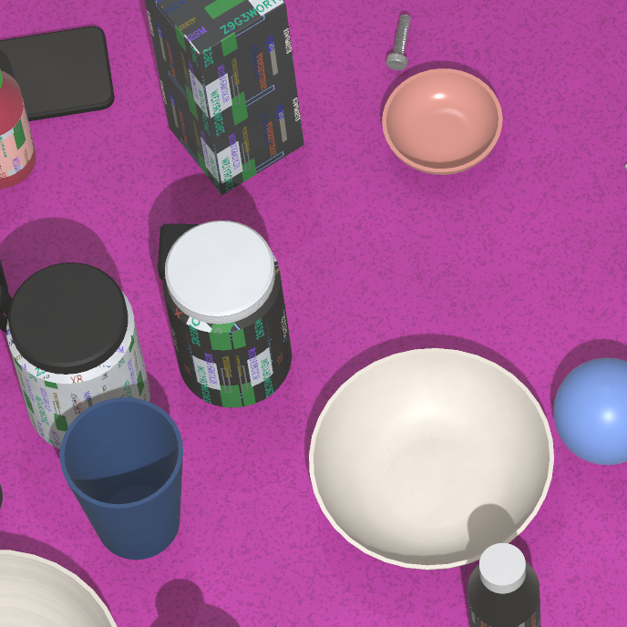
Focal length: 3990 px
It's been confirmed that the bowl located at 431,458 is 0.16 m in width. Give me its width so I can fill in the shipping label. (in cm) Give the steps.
True size = 16.0 cm, as given
Answer: 16.0 cm
